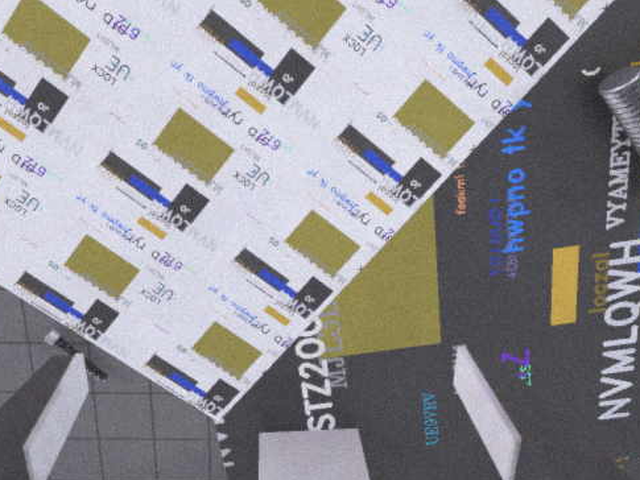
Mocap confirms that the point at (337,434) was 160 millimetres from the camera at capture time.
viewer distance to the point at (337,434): 160 millimetres
